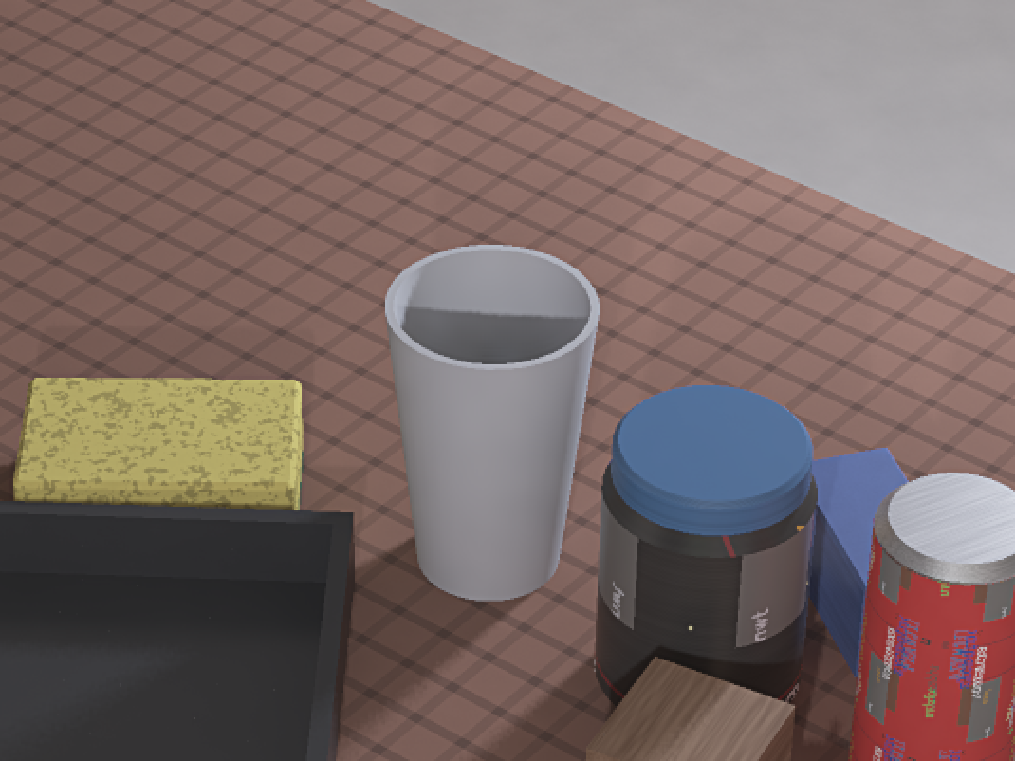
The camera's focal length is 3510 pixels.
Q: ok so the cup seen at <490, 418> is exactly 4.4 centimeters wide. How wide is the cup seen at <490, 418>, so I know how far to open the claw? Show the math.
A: Physical size = 4.4 cm (as stated)
No estimate is needed, so the answer is 4.4 cm.
